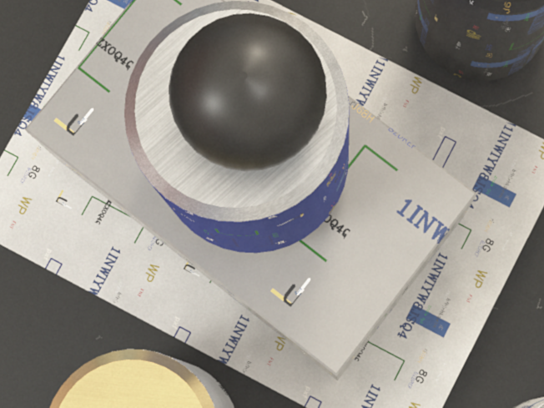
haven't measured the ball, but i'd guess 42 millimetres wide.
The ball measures 48 millimetres across.
